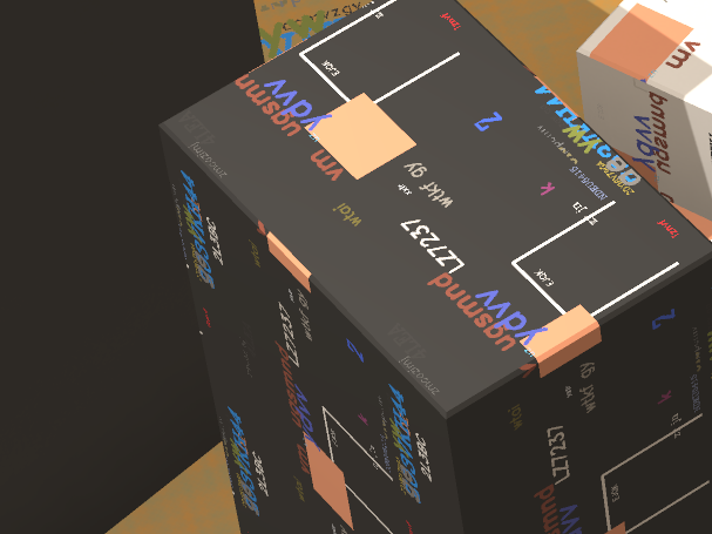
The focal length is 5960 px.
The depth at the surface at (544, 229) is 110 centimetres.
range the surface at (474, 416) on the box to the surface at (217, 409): 12.3 centimetres
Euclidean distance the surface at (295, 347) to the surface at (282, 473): 5.4 centimetres
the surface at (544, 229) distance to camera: 110 centimetres
